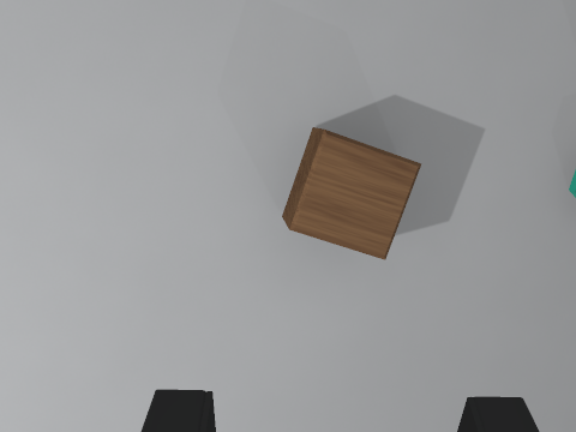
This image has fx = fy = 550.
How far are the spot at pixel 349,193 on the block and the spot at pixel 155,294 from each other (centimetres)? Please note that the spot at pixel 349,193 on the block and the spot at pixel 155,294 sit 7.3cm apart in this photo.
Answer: 7.3 cm
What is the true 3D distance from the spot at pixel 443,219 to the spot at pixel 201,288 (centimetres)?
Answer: about 8.6 cm
